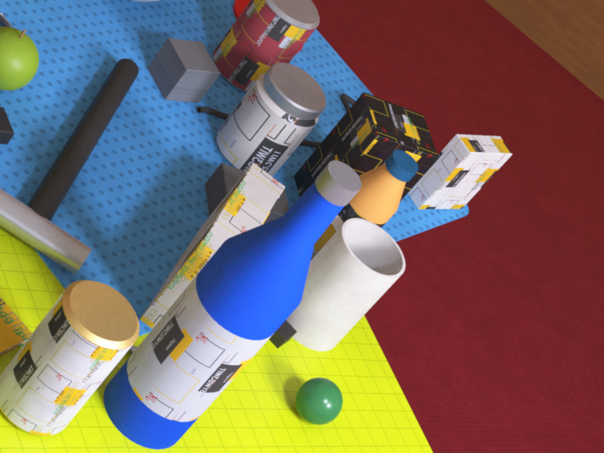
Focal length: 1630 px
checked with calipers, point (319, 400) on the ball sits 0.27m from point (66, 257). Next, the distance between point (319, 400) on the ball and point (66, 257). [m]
0.27m
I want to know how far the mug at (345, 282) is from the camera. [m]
about 1.57m
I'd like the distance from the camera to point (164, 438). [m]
about 1.4m
